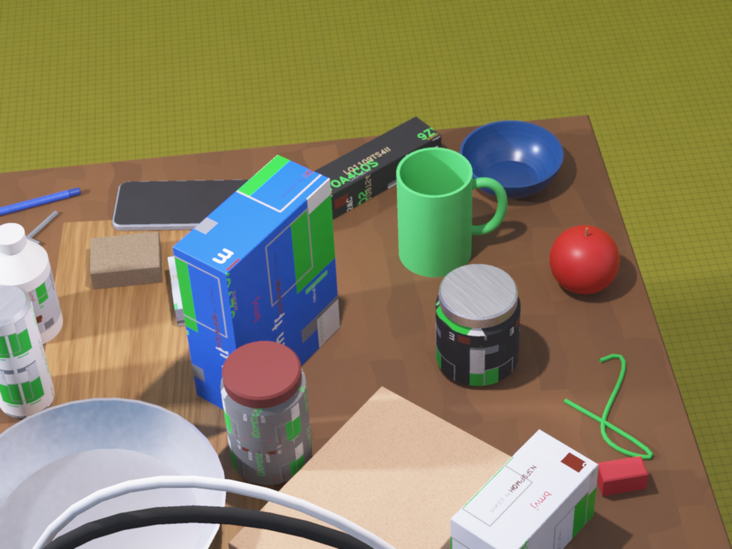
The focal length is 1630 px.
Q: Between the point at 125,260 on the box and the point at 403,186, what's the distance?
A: Roughly 0.3 m in a straight line.
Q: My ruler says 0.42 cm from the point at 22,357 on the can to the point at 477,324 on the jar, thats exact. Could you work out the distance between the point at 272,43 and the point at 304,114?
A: Around 0.24 m, point to point.
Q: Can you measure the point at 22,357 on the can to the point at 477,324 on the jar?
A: 0.42 cm can't be right. It looks like about 0.42 m.
